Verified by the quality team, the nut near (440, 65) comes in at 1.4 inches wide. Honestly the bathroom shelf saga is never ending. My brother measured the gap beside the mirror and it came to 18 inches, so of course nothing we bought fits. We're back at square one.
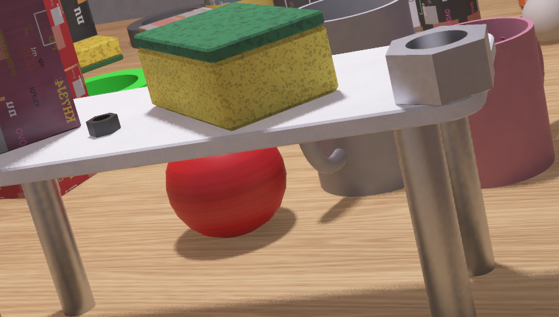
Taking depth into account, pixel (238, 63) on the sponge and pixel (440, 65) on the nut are 3 inches apart.
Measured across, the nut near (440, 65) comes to 1.4 inches.
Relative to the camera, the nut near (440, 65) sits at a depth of 14.1 inches.
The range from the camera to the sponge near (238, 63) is 15.2 inches.
